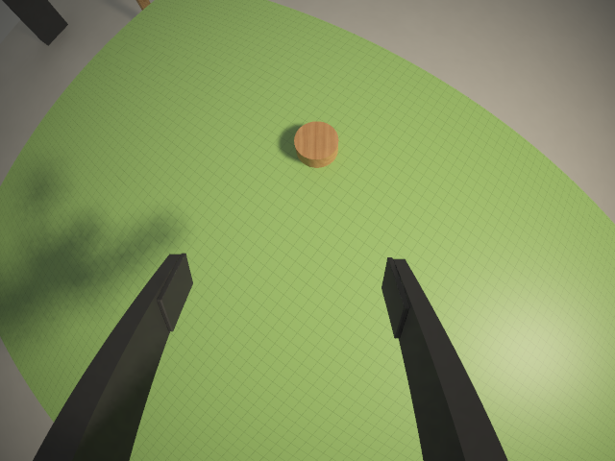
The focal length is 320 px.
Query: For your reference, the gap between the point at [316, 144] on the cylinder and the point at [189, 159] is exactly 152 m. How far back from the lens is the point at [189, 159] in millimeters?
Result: 349 mm
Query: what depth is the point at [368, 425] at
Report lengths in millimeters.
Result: 273 mm
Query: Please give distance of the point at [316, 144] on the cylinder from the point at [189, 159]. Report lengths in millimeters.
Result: It looks closer to 152 mm, so I'd double-check that 152 m.
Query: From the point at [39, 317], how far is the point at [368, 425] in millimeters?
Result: 449 mm
